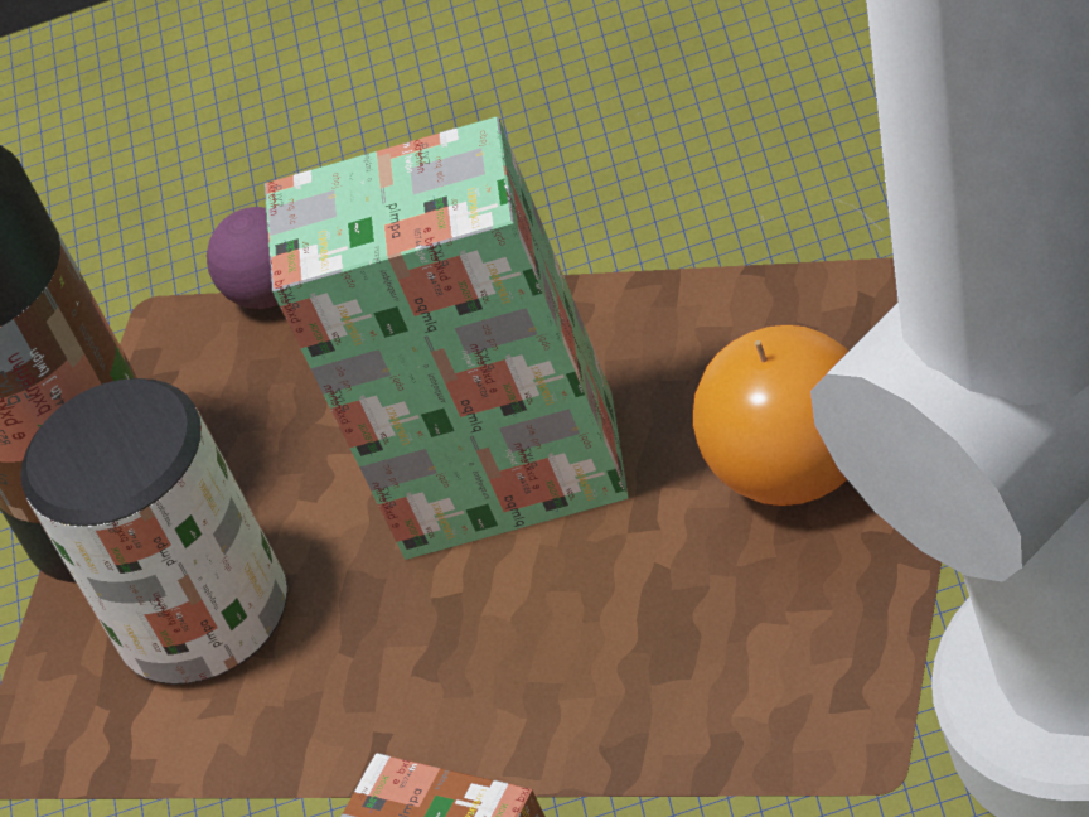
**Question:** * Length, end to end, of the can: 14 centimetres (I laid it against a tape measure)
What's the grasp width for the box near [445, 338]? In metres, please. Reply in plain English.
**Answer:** The box near [445, 338] measures 0.12 m across.

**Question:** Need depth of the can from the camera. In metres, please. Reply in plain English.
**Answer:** The depth of the can is 1.59 m.

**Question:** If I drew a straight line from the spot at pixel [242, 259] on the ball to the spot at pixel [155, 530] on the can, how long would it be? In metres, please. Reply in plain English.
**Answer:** From the spot at pixel [242, 259] on the ball to the spot at pixel [155, 530] on the can it is 0.23 m.

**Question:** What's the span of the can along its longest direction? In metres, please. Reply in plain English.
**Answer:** The span of the can along its longest direction is 0.14 m.

